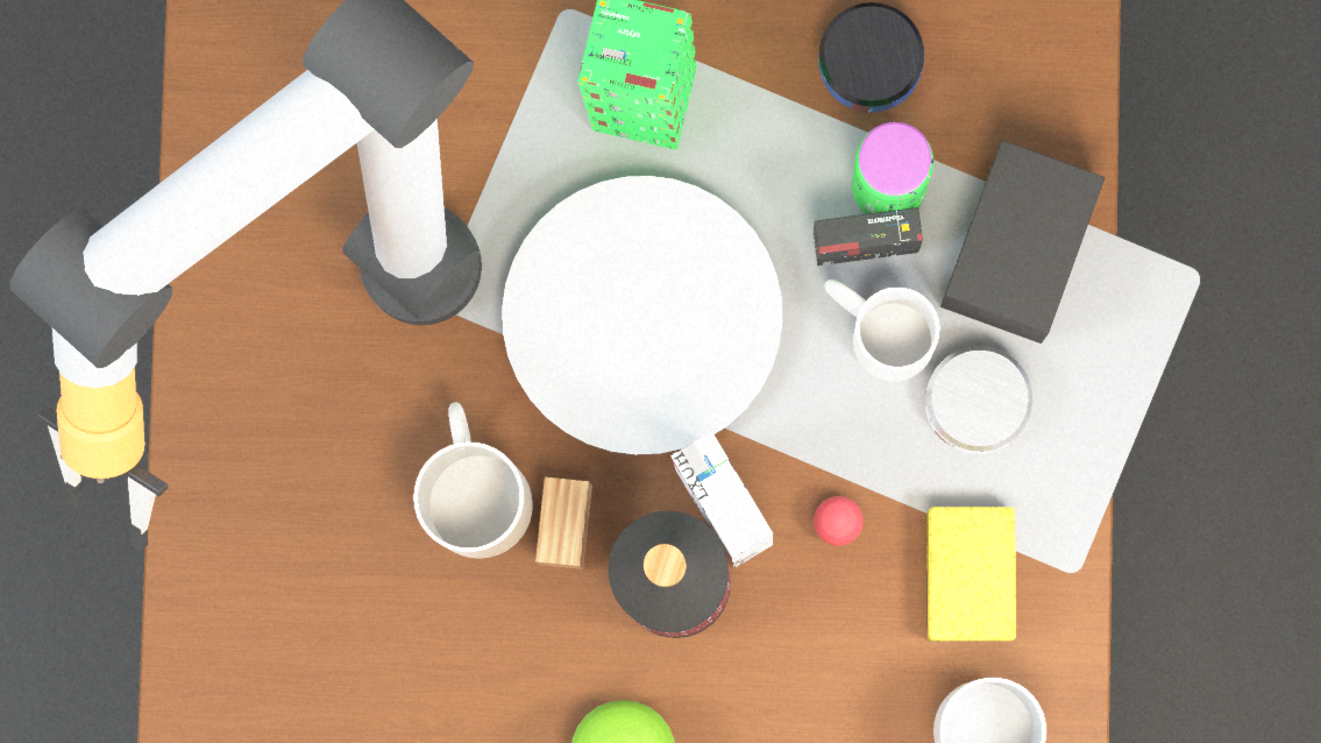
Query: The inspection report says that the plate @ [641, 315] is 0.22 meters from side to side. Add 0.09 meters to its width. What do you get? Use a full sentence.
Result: That would be 0.31 meters.
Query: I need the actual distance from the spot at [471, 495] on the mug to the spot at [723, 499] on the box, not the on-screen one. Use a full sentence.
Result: As the crow flies, the spot at [471, 495] on the mug to the spot at [723, 499] on the box is 0.26 meters.
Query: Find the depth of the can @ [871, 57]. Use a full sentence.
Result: The z-distance from the camera to the can @ [871, 57] is 2.75 meters.
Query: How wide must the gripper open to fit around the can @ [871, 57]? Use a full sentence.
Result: The can @ [871, 57] has a width of 0.08 meters.
